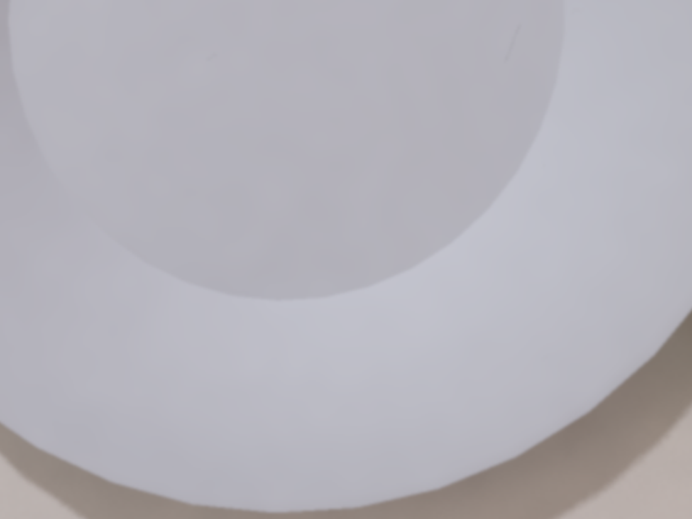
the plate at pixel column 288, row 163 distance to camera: 0.237 m
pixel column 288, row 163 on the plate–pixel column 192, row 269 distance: 0.03 m
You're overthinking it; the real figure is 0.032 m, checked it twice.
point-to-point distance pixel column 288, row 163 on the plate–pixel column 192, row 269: 0.032 m
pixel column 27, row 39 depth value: 0.238 m
